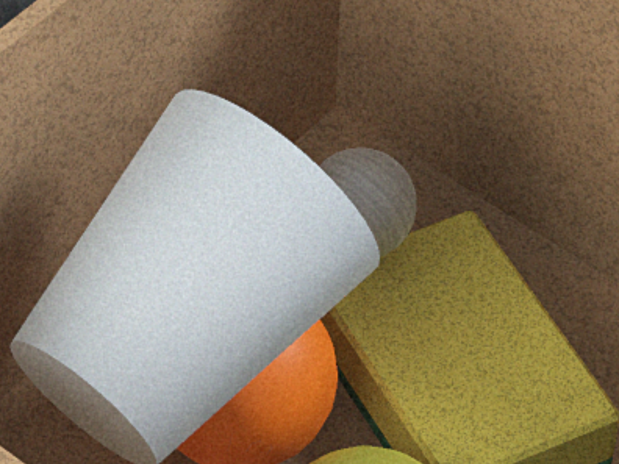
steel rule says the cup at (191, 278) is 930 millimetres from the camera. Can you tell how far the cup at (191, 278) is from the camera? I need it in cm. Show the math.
Depth = 93.0 cm, as given
No estimate is needed, so the answer is 93.0 cm.
